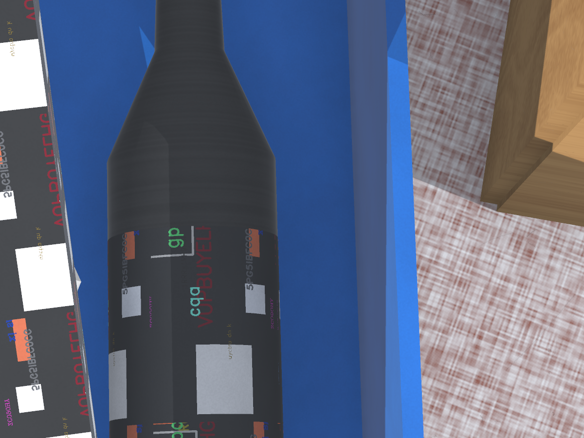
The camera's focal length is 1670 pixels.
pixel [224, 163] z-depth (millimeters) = 716
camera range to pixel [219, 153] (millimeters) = 716
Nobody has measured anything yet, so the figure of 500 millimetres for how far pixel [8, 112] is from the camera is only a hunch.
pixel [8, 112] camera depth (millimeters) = 527
